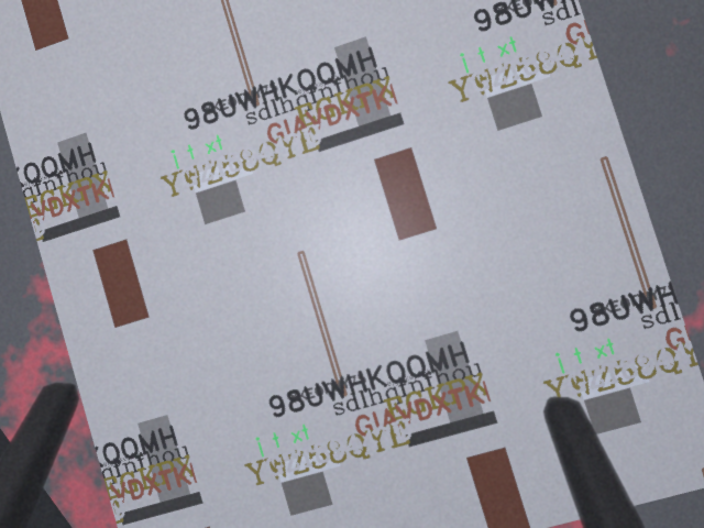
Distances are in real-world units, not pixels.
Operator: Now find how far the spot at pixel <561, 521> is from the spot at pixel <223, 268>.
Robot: about 14.5cm
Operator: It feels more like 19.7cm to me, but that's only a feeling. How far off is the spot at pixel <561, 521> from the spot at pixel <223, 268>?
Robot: about 14.5cm
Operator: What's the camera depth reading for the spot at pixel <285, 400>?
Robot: about 21.5cm
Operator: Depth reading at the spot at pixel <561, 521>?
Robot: about 21cm
